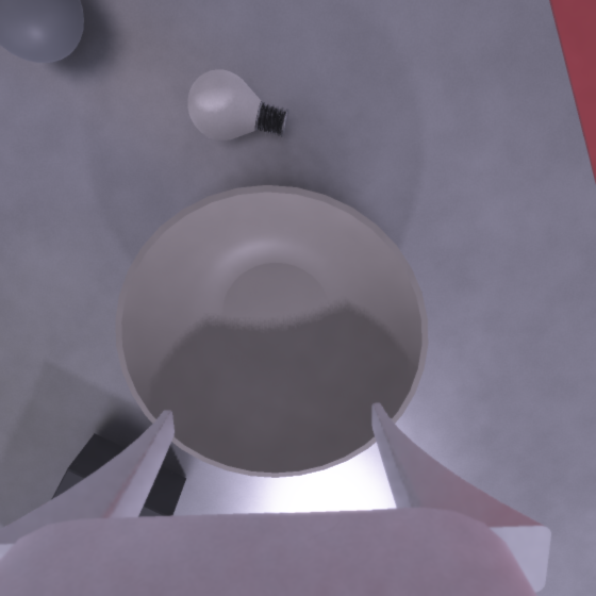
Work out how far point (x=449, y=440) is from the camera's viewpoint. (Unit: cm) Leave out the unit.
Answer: 29.5
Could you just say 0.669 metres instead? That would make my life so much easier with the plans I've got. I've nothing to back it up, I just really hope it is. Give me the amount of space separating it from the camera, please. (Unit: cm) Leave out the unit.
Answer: 29.5
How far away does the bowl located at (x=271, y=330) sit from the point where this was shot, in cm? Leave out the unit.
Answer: 27.1
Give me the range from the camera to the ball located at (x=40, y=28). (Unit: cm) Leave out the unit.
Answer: 19.8
